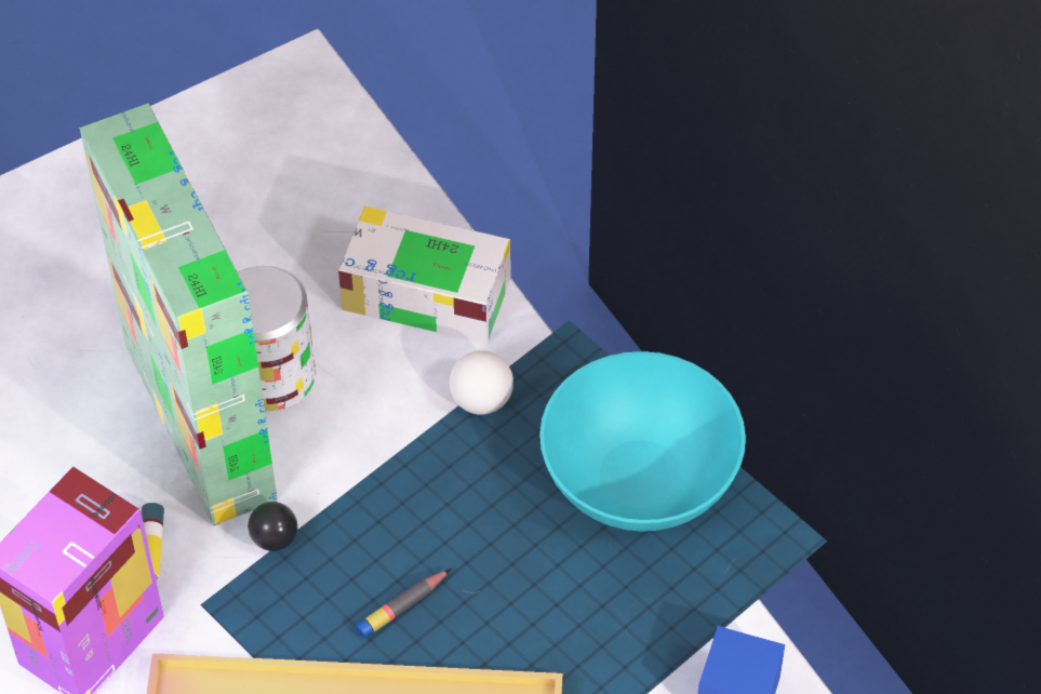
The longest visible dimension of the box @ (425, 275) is 14 centimetres.
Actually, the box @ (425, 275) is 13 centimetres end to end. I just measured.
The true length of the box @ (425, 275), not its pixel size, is 13 centimetres.
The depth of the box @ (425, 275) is 220 centimetres.
